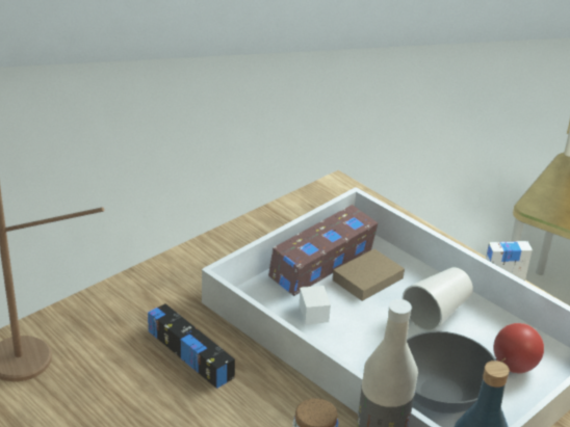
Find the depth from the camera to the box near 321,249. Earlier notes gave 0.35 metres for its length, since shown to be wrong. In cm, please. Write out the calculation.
True span ≈ 22.4 cm
Edge pixels: (272, 278), (371, 219)
Span in pixels = √((371 − 272)² + (278 − 219)²) = 115 px
Focal length ≈ 1050 px
Depth = focal length × true span / span in pixels = 1050 × 22.4 / 115 = 204.5 cm
